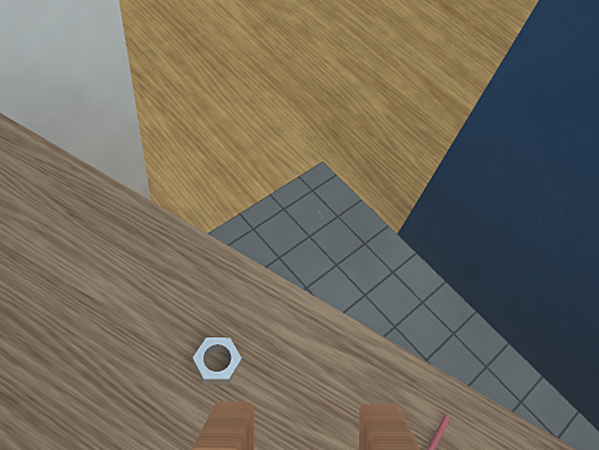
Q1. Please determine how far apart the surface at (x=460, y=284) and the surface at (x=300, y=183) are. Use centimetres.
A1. about 56.4 cm

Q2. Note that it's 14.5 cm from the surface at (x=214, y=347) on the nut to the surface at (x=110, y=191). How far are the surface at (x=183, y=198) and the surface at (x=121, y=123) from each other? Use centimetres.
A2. about 56.1 cm

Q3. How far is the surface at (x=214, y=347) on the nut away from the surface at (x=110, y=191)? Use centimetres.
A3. 14.5 cm

